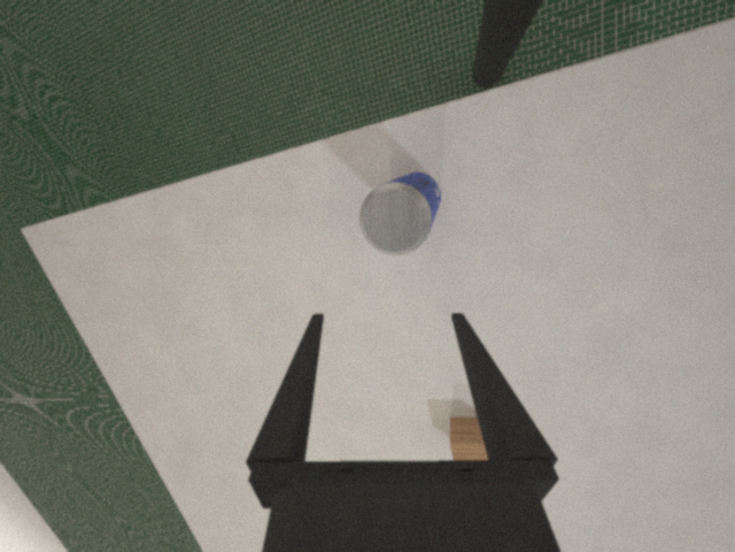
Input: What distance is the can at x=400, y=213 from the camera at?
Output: 22.2 cm.
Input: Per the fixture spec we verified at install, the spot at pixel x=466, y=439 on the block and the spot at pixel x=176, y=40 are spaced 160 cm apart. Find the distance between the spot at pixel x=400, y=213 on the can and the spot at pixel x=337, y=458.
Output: I get 47.1 cm.
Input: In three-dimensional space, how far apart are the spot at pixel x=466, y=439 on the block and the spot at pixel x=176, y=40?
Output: Straight line: 160 cm.
